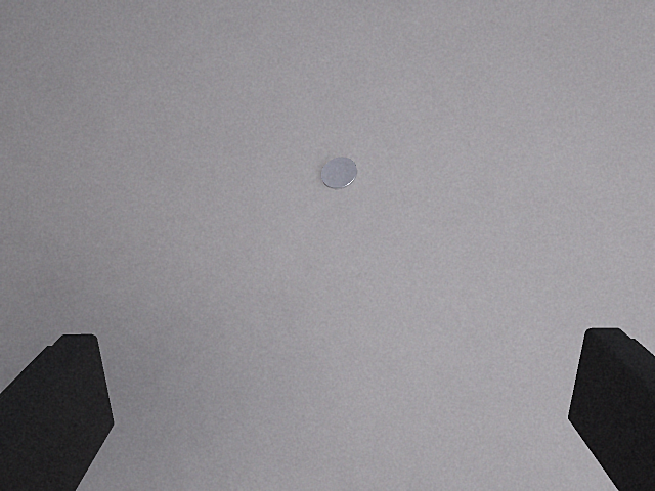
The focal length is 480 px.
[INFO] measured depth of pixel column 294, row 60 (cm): 34.4
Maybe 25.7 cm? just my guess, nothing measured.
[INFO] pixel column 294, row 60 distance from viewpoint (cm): 34.4
